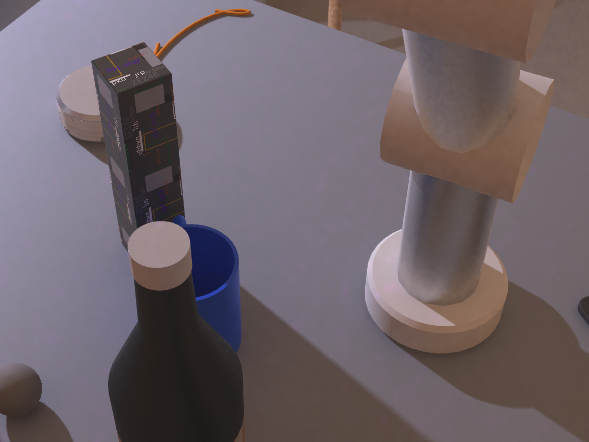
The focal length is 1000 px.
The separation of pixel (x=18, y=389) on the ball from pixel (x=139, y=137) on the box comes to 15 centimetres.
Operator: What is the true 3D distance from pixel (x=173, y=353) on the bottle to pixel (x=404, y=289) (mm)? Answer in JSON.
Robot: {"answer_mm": 236}
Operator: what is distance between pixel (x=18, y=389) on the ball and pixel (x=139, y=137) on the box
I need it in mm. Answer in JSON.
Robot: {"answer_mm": 150}
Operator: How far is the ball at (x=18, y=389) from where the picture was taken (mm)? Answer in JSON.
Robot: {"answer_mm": 536}
